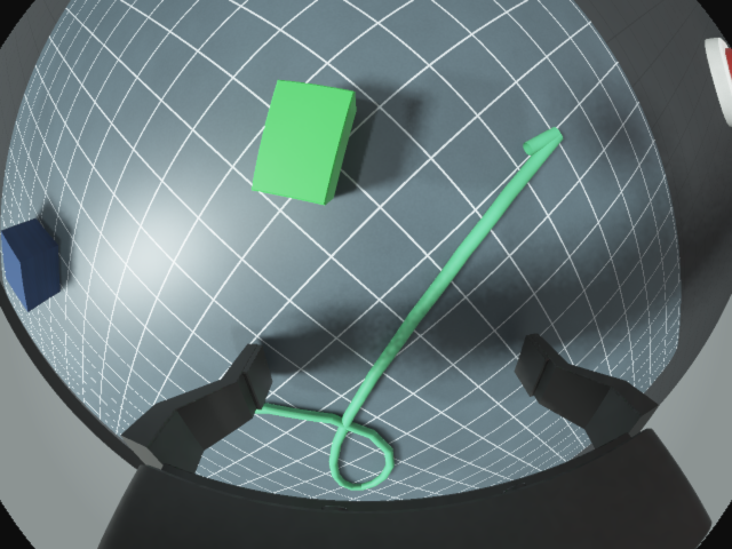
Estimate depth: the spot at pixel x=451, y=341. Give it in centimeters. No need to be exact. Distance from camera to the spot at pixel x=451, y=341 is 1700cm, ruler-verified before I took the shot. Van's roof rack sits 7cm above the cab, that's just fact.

That 1700cm doesn't fit this picture. I'd estimate 10cm.

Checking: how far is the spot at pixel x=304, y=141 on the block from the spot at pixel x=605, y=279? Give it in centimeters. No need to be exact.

roughly 13cm

